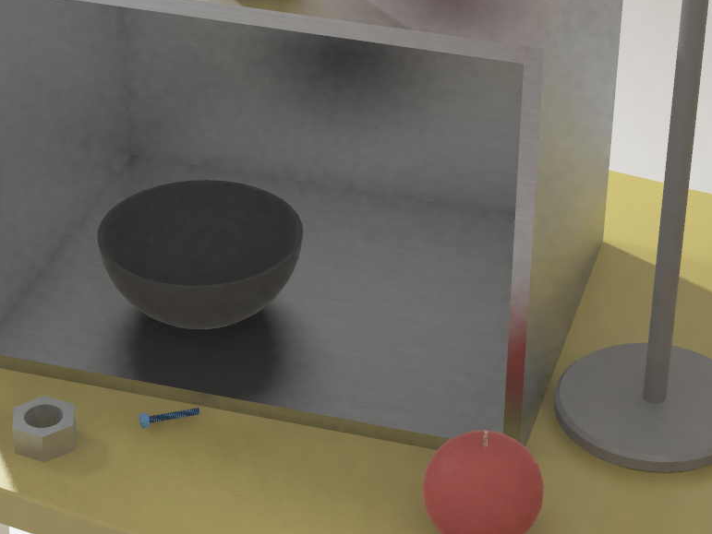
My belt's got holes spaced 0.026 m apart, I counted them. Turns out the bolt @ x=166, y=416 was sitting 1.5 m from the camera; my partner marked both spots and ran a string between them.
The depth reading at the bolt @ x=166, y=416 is 1.5 m.
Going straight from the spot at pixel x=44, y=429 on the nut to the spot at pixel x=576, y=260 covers 0.4 m.
